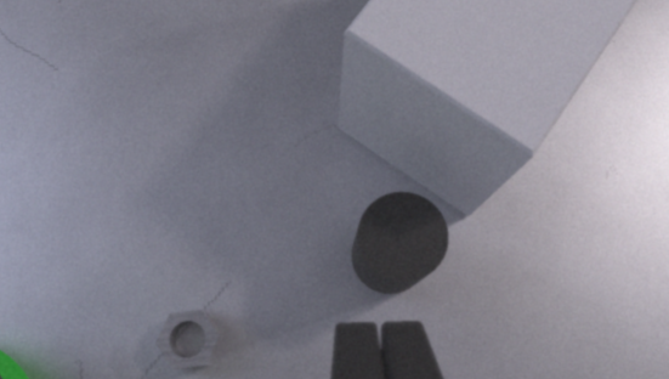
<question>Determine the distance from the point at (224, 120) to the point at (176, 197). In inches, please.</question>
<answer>1.2</answer>
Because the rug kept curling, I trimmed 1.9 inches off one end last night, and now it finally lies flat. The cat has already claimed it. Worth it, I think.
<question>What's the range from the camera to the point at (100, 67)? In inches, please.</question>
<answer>8.3</answer>
